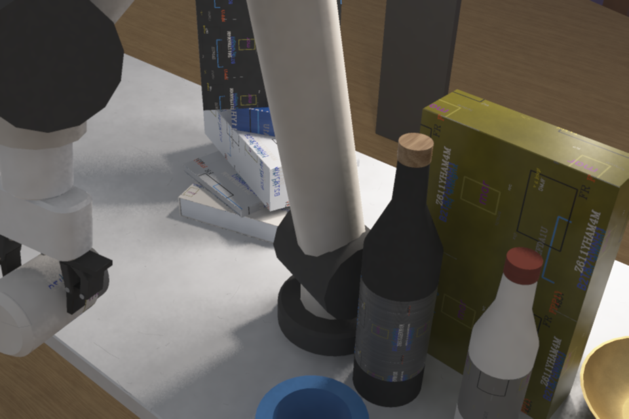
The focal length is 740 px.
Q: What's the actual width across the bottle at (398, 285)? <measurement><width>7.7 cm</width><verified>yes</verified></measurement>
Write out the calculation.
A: Real size: about 7.7 cm (from the question)
So the width is 7.7 cm.
